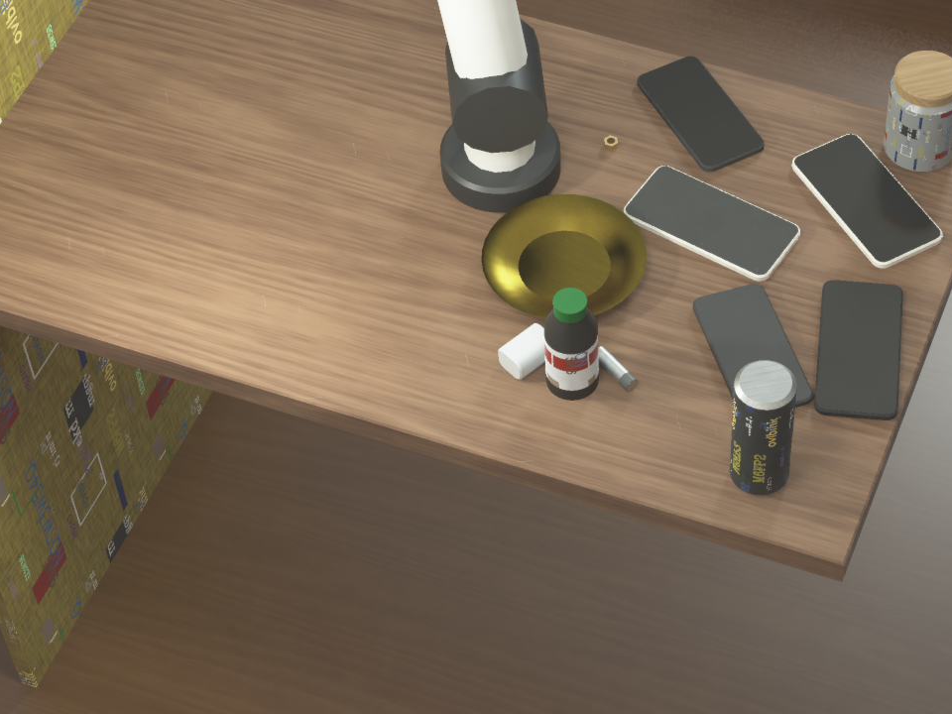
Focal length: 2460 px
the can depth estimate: 2.1 m
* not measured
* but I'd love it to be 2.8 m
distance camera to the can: 2.1 m
